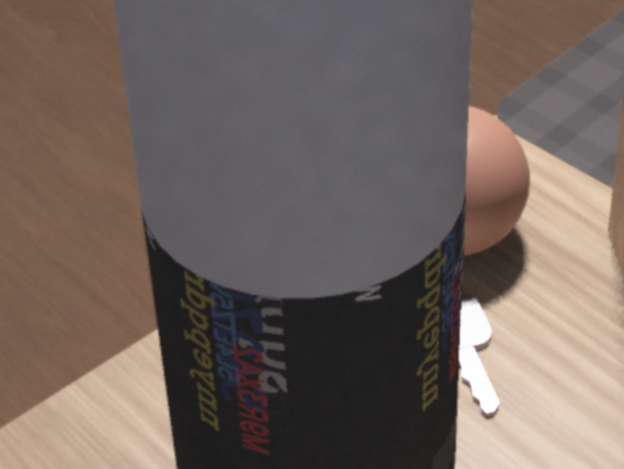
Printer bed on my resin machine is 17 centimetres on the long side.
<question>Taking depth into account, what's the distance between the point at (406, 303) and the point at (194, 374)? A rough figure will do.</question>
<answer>approx. 7 centimetres</answer>
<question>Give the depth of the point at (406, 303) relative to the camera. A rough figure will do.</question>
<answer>approx. 45 centimetres</answer>
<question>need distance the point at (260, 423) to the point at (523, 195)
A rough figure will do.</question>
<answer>approx. 20 centimetres</answer>
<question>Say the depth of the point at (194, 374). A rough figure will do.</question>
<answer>approx. 47 centimetres</answer>
